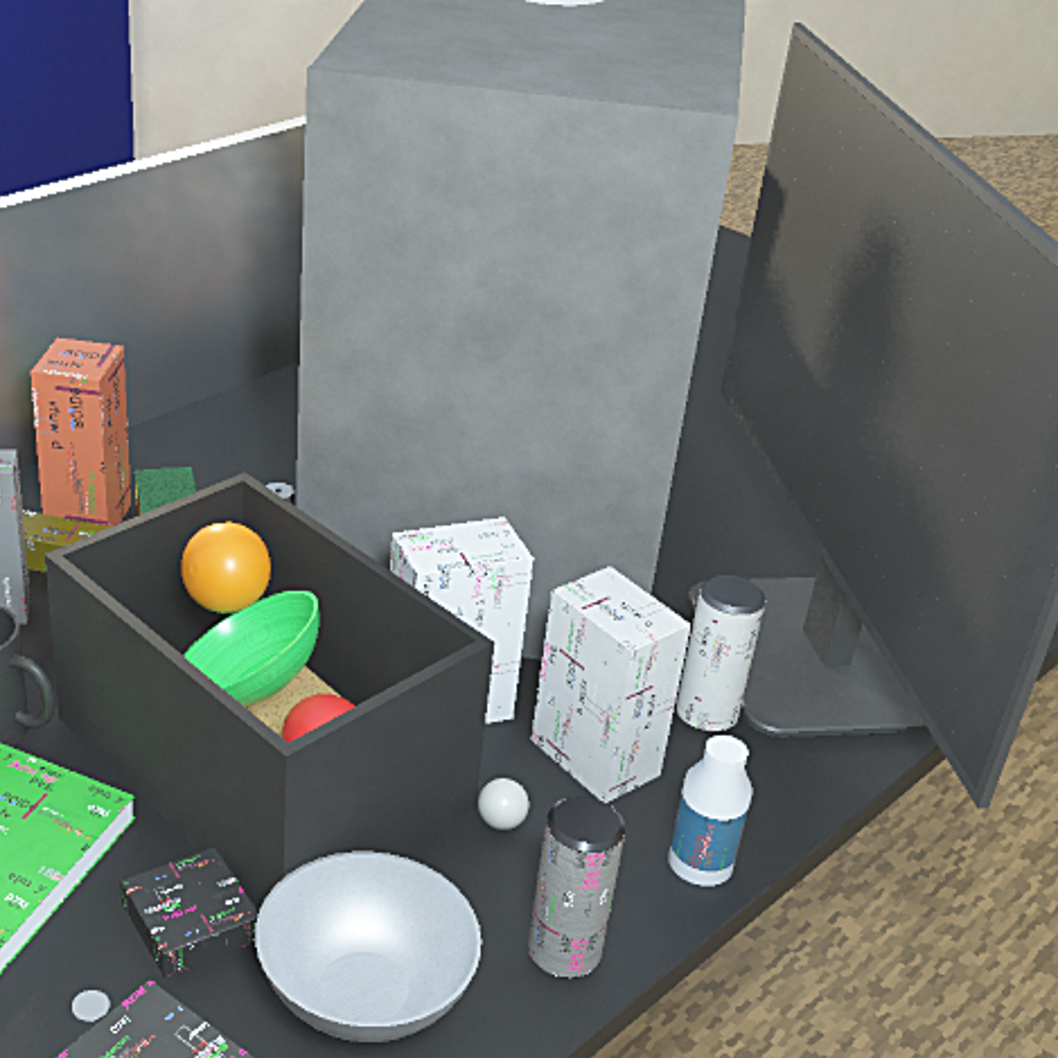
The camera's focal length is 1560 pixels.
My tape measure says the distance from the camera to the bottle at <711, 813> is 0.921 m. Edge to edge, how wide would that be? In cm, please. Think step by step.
Depth = 92.1 cm, as given
Edge pixels: (679, 803), (745, 817)
Size in pixels = √((745 − 679)² + (817 − 803)²) = 67 px
Real size = depth × size in pixels / focal length = 92.1 × 67 / 1560 = 4.0 cm
